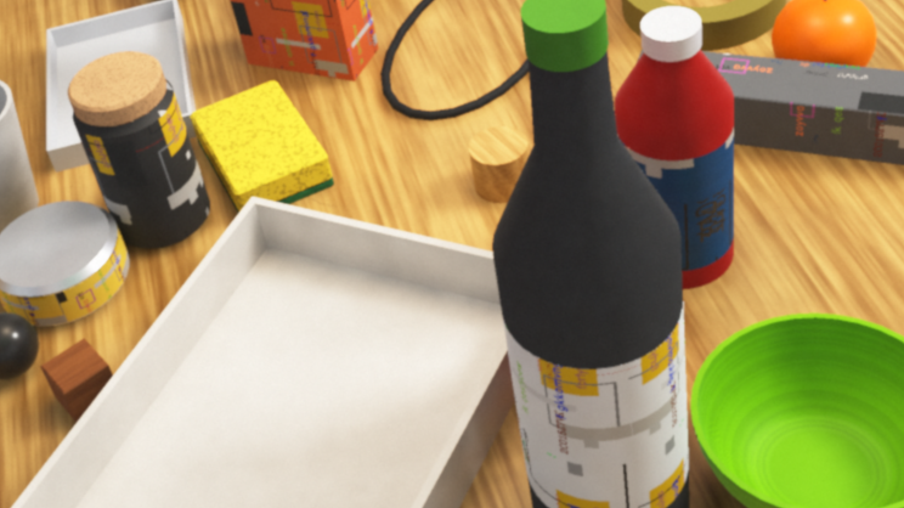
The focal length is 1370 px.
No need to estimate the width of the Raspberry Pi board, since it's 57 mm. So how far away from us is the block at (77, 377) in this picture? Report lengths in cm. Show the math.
Actual size: about 3.3 cm
Endpoints: (55, 397), (101, 358)
Size in the image = sqrt((101 - 55)^2 + (397 - 358)^2) = 60 px
Depth = focal length * actual size / size in the image = 1370 * 3.3 / 60 = 75.3 cm
